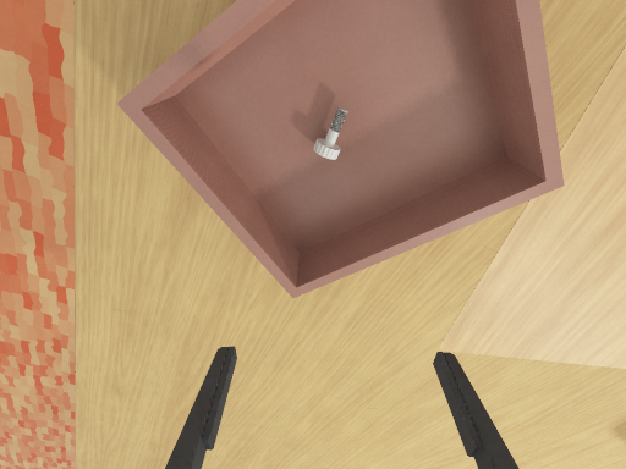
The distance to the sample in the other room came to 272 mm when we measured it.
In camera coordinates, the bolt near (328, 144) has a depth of 158 mm.
